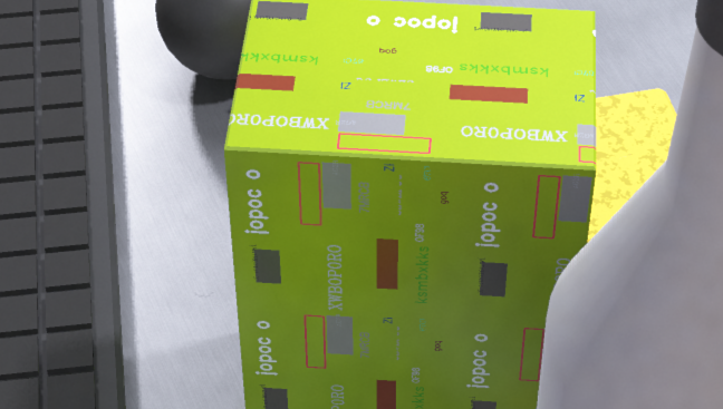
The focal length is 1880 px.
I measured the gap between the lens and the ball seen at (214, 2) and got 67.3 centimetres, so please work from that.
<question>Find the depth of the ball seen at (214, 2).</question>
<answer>67.3 centimetres</answer>
